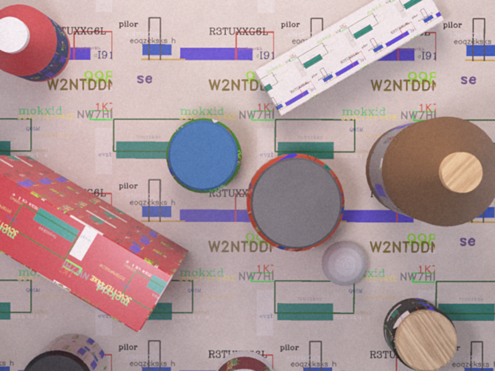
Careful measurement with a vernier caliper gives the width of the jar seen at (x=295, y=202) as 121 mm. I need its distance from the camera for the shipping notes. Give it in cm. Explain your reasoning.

Physical span ≈ 12.1 cm (given)
Edges: (246, 202), (344, 202)
Span in the image = 344 - 246 = 98 px
Focal length ≈ 1340 px
Distance = focal length × physical span / span in the image = 1340 × 12.1 / 98 = 165.4 cm
